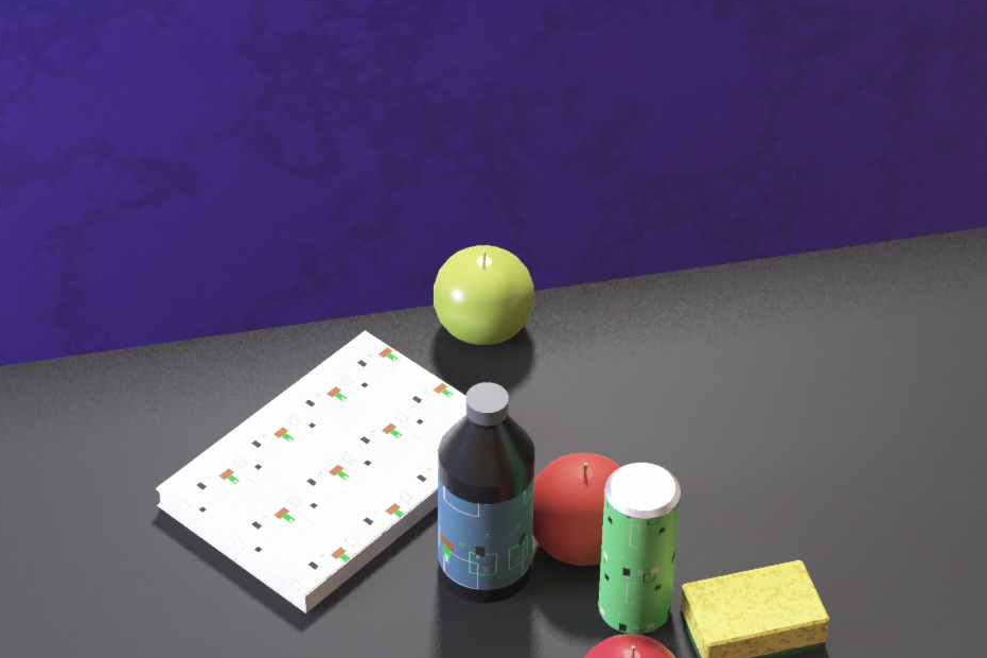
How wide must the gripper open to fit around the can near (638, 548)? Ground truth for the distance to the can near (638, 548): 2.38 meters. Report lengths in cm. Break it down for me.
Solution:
Depth = 238.0 cm (as stated)
Opposite edges: (602, 546), (675, 550)
Span in the image = √((675 − 602)² + (550 − 546)²) = 73 px
Focal length ≈ 2880 px
Real span = depth × span in the image / focal length = 238.0 × 73 / 2880 = 6.0 cm
